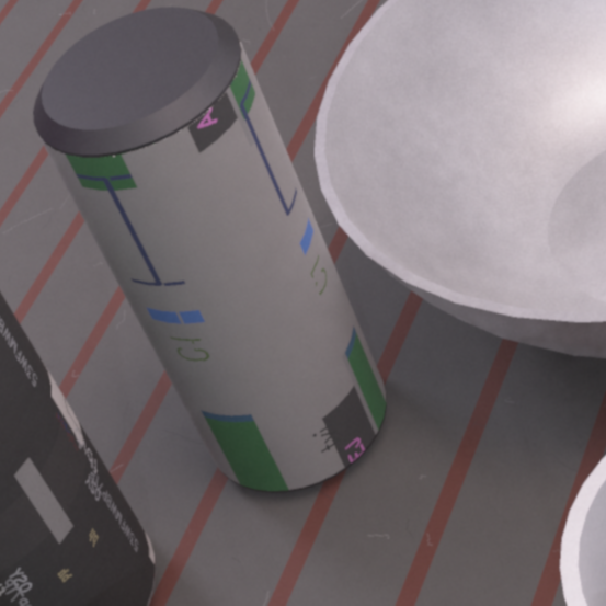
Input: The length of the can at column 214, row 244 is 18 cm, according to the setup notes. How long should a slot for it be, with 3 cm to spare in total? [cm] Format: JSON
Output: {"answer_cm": 21}
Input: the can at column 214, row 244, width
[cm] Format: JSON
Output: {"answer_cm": 6.7}
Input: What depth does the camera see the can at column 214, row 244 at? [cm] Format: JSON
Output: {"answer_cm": 53.1}
